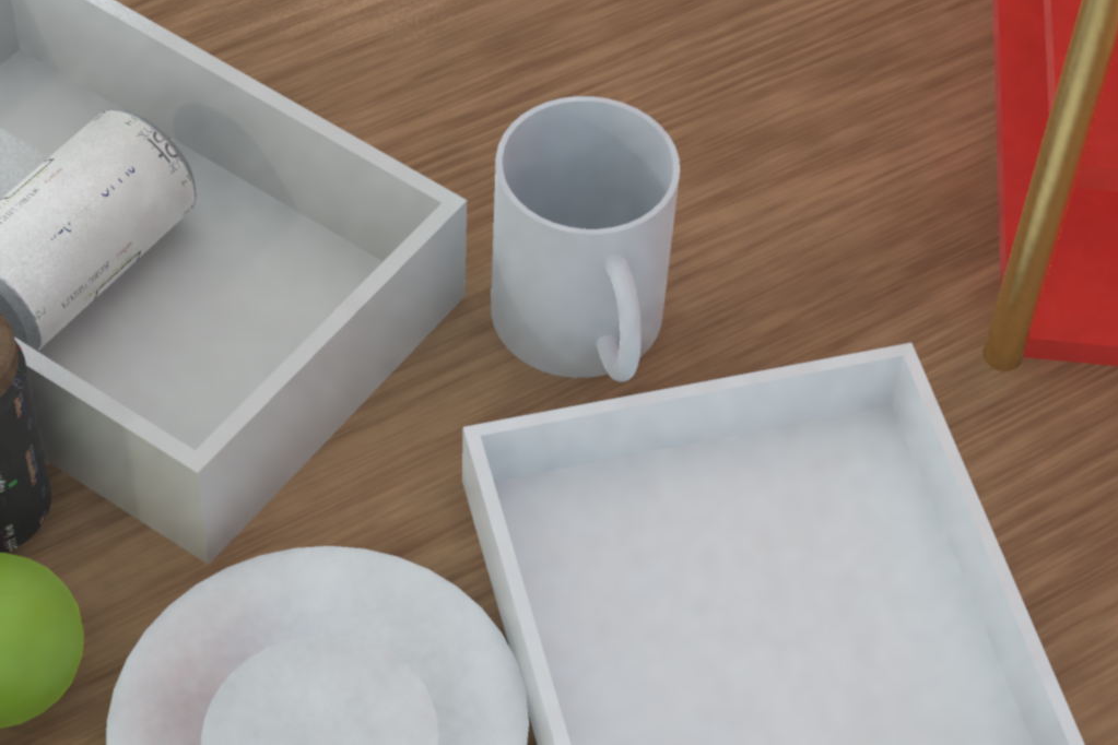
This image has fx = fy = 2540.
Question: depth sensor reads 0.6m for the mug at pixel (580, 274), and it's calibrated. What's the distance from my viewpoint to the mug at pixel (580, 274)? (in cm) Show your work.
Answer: Depth = 60.0 cm (given)
No estimate is needed, so the answer is 60.0 cm.
